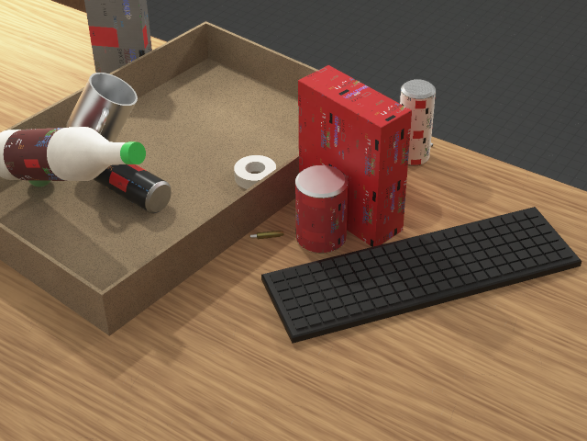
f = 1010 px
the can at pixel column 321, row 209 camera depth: 141 centimetres.
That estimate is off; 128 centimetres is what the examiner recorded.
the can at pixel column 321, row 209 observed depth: 128 centimetres.
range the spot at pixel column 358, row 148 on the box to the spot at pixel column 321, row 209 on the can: 9 centimetres.
